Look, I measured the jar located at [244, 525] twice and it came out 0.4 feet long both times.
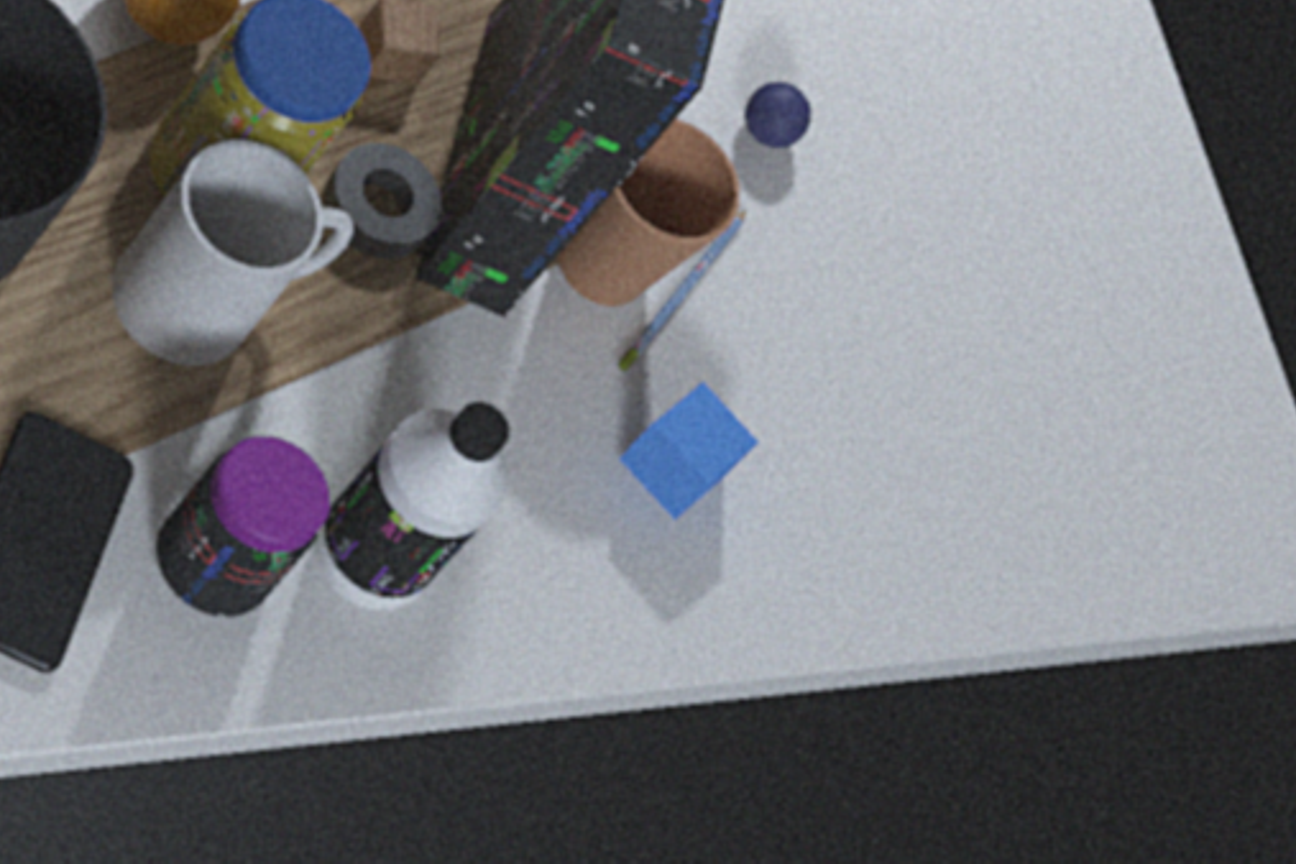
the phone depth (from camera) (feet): 12.3
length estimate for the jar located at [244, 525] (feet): 0.4
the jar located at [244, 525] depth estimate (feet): 12.2
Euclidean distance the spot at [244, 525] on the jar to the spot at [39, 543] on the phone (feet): 0.5
